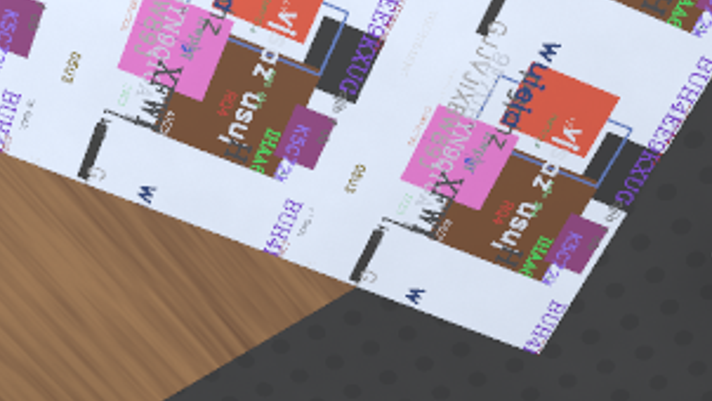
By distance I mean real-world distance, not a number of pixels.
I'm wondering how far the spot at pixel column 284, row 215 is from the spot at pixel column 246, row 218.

0.5 inches

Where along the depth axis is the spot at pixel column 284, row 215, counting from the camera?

16.4 inches

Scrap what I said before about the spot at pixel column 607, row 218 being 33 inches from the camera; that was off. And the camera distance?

16.4 inches

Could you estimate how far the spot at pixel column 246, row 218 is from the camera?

16.4 inches

